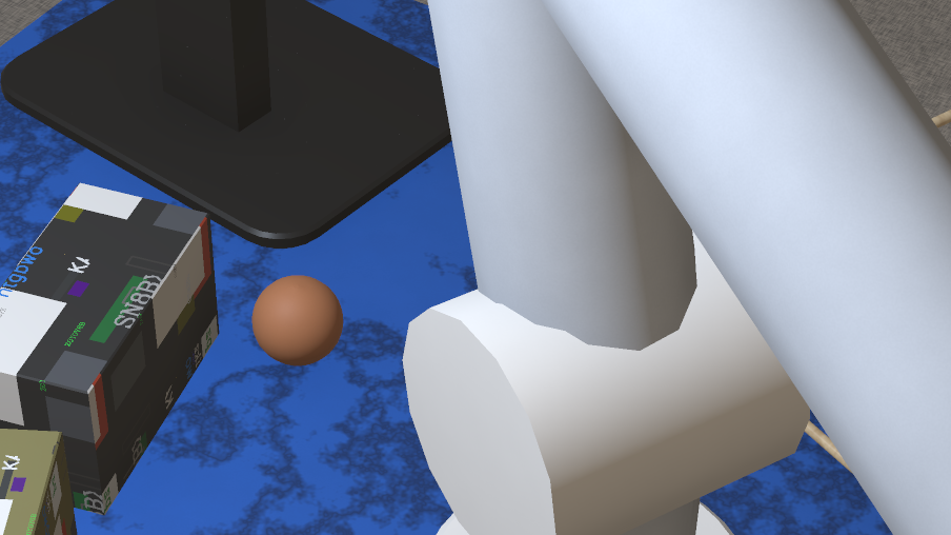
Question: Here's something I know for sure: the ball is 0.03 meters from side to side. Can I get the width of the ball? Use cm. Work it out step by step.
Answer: Physical size ≈ 3.0 cm, as given
There's nothing to calculate: the width is 3.0 cm.
